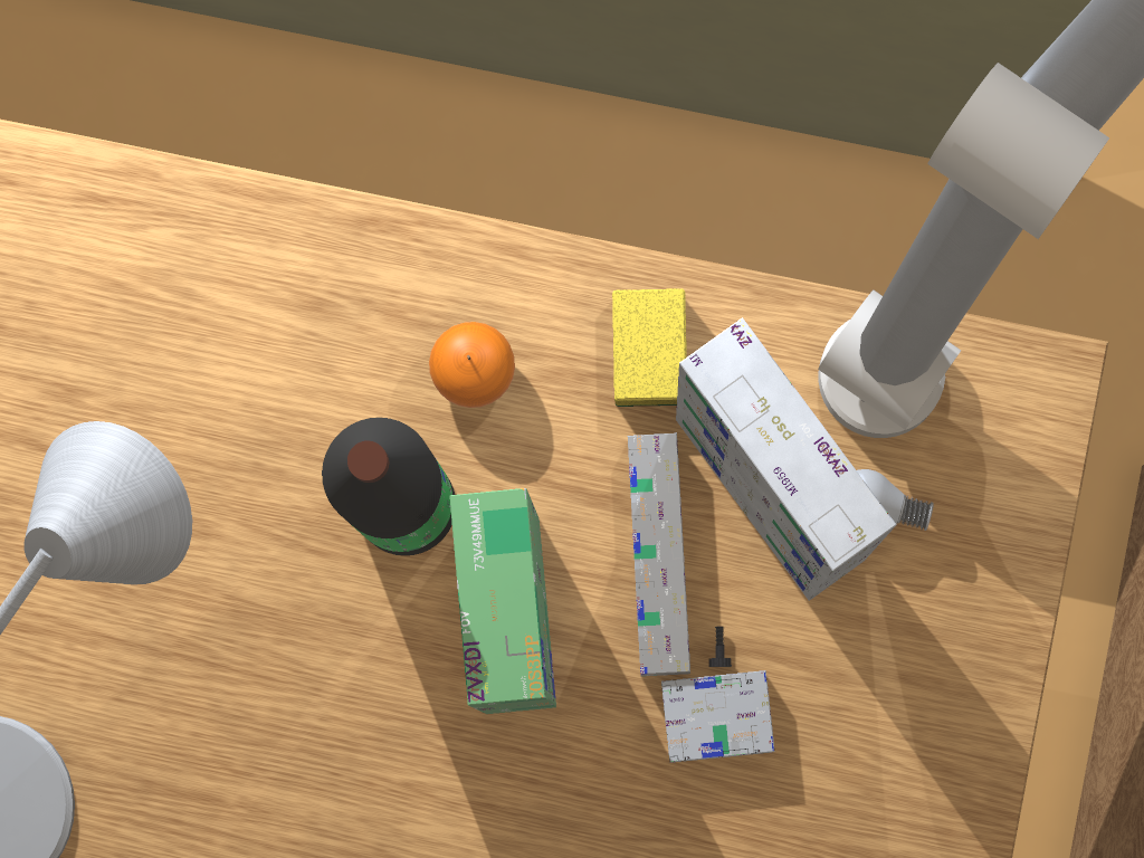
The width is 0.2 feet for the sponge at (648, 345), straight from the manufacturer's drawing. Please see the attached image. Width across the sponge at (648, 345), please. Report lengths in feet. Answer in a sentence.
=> The answer is 0.2 feet.
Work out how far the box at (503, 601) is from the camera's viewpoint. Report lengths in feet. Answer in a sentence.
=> It's 6.7 feet away.
